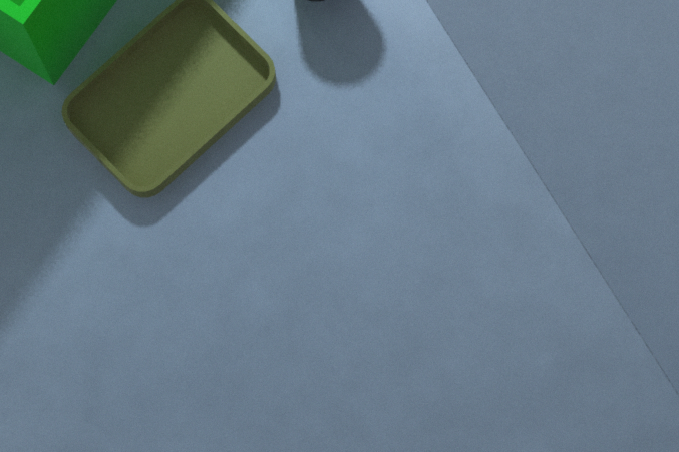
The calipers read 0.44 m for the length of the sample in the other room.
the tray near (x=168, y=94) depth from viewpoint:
1.76 m
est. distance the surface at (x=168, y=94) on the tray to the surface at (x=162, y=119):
0.03 m
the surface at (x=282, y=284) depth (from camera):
1.72 m
